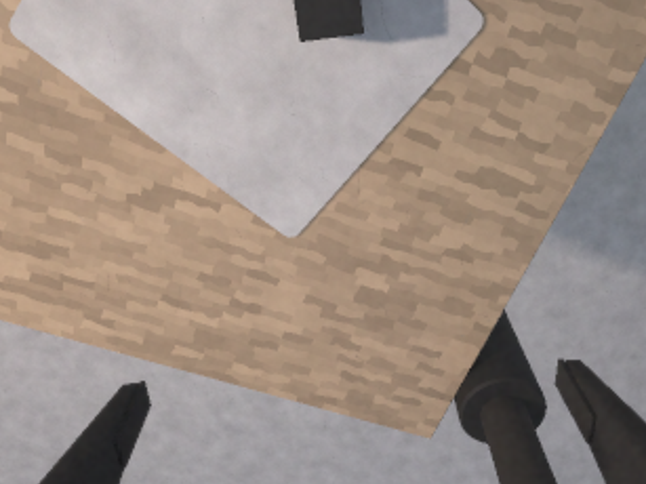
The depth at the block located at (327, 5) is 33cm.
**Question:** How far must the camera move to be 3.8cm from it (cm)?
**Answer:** 29.2cm.

